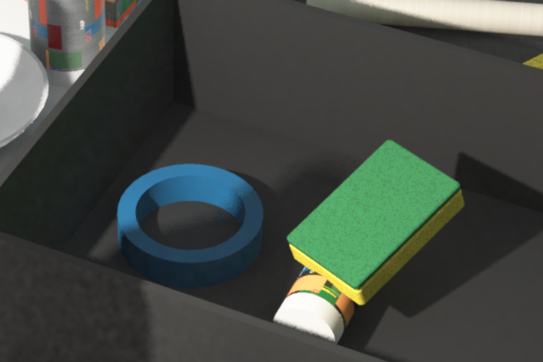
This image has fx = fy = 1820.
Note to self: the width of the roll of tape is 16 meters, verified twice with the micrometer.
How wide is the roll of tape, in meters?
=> 16 meters can't be right. It looks like about 0.1 meters.
